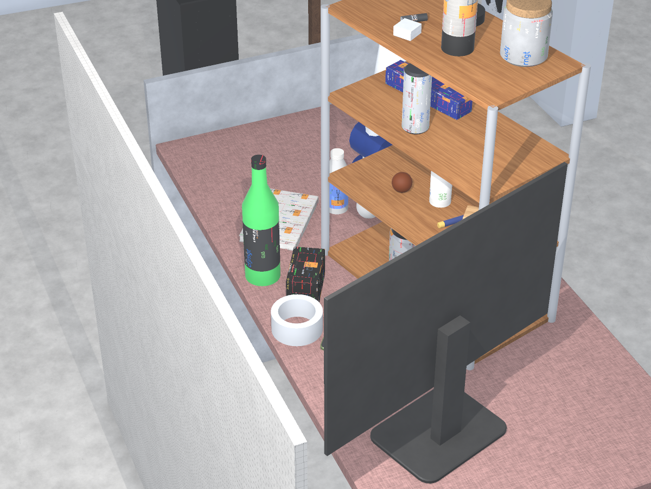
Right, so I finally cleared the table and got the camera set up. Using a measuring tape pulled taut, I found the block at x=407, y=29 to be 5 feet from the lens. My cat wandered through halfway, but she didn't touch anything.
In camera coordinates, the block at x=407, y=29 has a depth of 5 feet.
